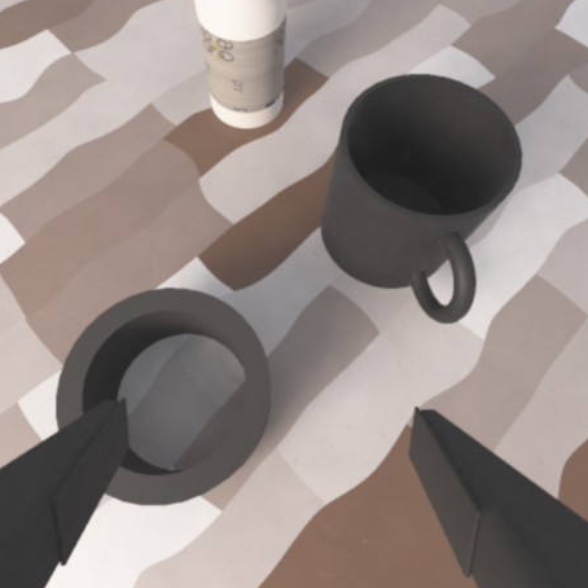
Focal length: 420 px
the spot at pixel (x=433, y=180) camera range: 28 centimeters
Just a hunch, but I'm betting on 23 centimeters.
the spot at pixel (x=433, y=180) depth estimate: 28 centimeters
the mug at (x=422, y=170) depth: 28 centimeters
